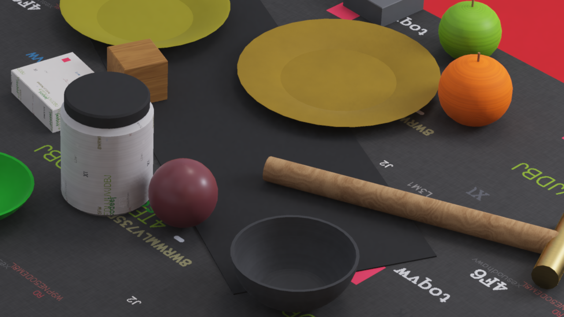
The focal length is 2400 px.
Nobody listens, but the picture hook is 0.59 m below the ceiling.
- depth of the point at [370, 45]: 2.58 m
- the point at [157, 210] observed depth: 2.28 m
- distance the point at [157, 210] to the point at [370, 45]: 0.41 m
